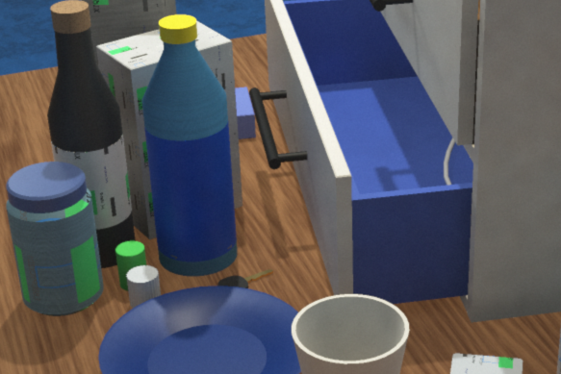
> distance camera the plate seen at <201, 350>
about 0.967 metres
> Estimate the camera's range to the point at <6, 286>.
about 1.066 metres
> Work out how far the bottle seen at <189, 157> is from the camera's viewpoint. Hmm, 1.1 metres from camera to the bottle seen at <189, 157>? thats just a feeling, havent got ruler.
about 1.009 metres
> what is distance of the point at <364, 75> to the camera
about 1.364 metres
